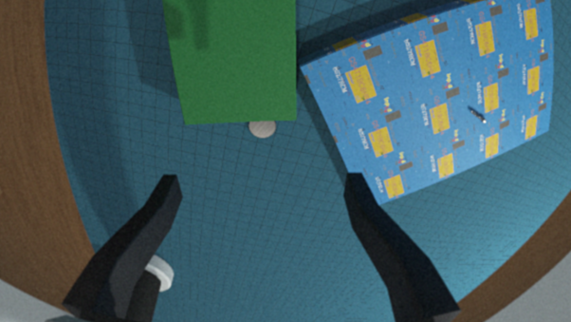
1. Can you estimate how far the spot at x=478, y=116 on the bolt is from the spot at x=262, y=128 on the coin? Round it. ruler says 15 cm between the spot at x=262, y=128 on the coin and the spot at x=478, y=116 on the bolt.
It's 15 cm, as stated.
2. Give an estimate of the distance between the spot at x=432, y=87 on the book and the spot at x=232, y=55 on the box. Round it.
It comes to 12 cm.
